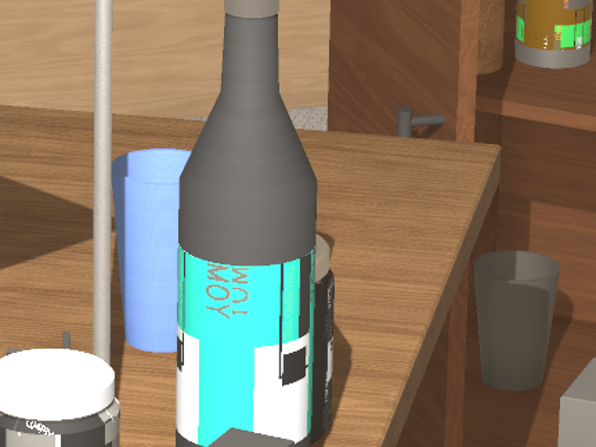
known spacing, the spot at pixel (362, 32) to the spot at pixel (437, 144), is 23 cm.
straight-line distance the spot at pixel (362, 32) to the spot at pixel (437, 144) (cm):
23
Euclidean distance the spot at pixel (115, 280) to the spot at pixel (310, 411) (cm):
29
